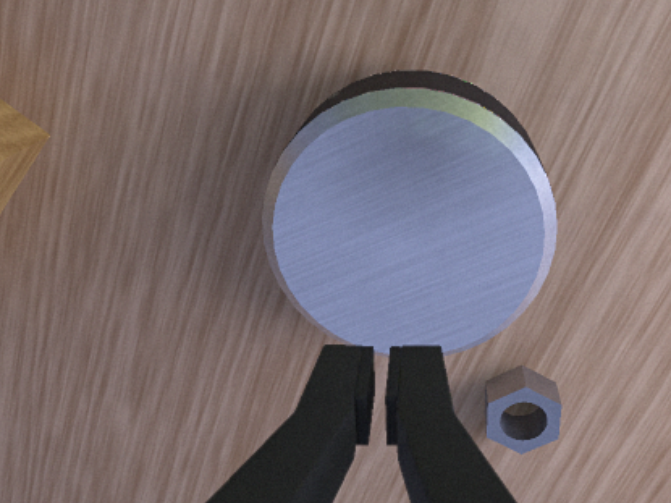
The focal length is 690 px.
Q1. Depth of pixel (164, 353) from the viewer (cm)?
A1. 26.6cm

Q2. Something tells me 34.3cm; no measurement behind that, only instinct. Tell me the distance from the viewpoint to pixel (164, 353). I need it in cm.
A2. 26.6cm

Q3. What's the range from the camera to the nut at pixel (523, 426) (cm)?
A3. 25.1cm

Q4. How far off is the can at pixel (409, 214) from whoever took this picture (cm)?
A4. 19cm

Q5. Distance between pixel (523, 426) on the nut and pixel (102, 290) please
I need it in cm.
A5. 16.1cm

